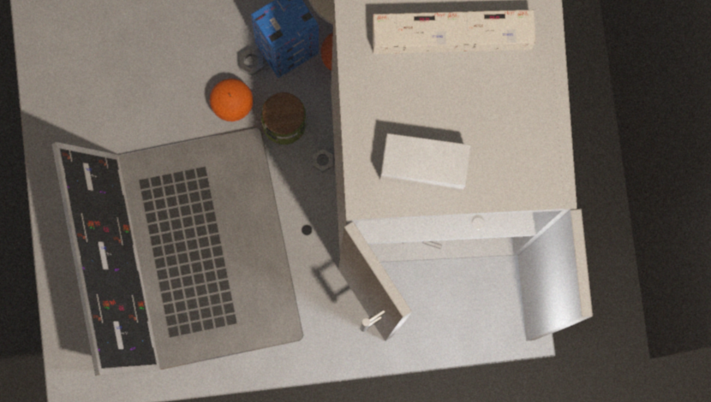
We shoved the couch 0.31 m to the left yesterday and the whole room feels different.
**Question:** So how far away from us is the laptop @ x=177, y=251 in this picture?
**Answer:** About 2.75 m.

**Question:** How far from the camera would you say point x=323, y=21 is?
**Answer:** About 2.82 m.

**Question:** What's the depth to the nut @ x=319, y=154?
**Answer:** About 2.77 m.

